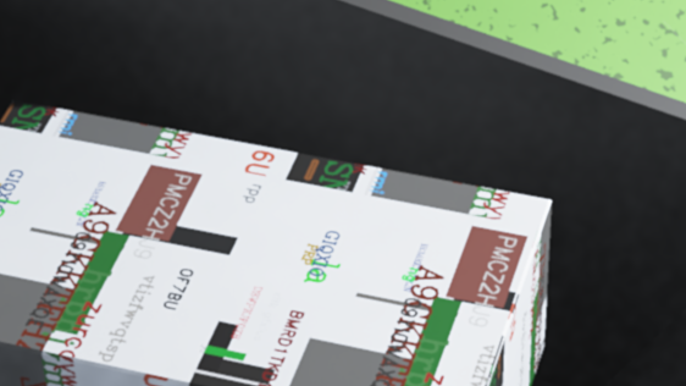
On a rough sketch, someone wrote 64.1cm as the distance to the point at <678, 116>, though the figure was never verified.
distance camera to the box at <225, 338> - 63.3cm
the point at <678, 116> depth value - 70.7cm
